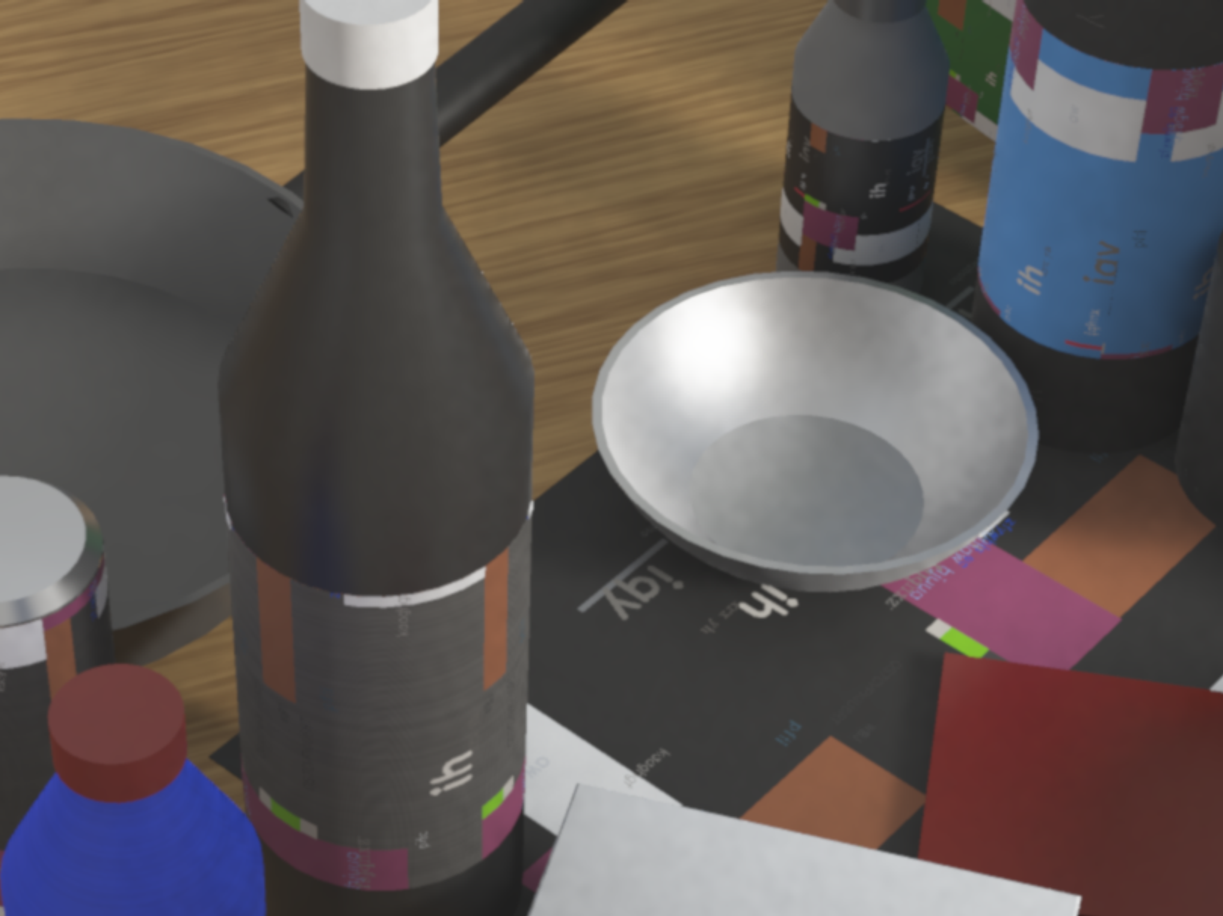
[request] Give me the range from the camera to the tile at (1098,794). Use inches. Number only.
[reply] 38.4
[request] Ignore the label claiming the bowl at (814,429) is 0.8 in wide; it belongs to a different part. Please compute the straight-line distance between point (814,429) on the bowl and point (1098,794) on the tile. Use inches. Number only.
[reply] 6.6
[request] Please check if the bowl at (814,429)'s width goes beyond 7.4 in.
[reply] No.
